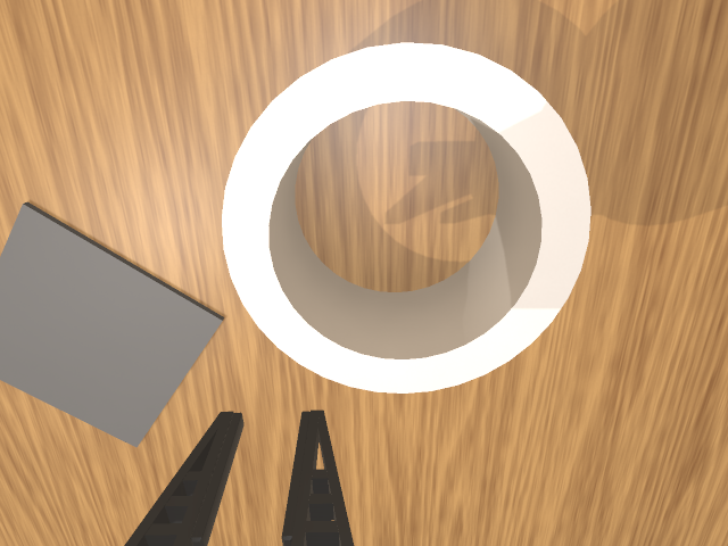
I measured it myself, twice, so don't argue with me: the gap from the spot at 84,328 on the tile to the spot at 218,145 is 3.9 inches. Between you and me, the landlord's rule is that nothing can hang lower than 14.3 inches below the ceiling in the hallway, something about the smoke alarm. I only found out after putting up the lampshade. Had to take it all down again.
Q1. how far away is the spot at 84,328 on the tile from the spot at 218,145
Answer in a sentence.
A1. Taking depth into account, the spot at 84,328 on the tile and the spot at 218,145 are 3.9 inches apart.

